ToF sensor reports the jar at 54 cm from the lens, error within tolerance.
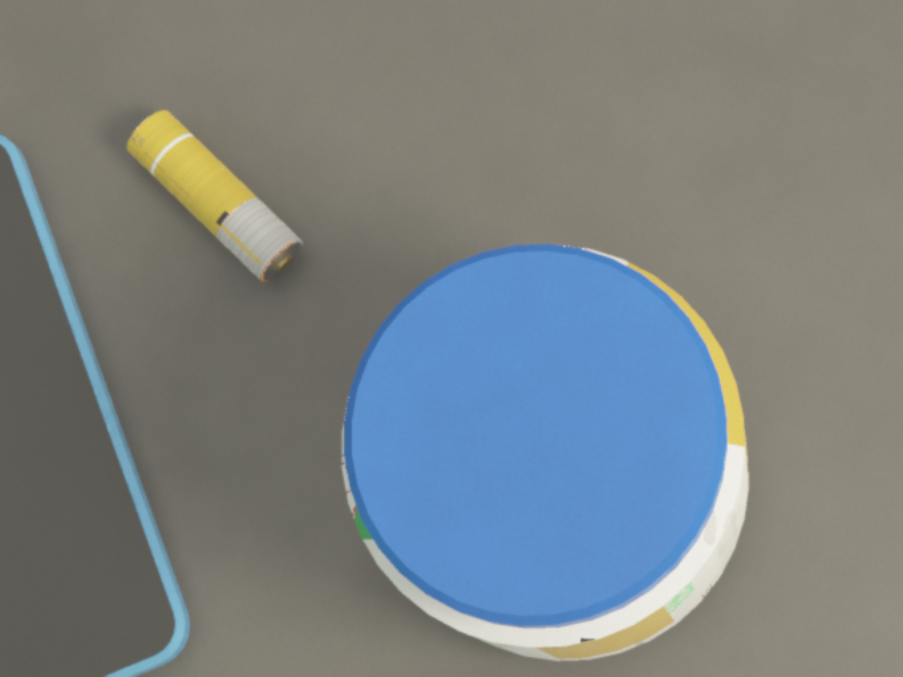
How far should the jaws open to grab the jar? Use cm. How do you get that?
Distance = 54.0 cm (given)
Opposite edges: (353, 384), (744, 514)
Apparent size = √((744 - 353)² + (514 - 384)²) = 412 px
Focal length ≈ 2490 px
Real size = distance · apparent size / focal length = 54.0 · 412 / 2490 = 8.9 cm
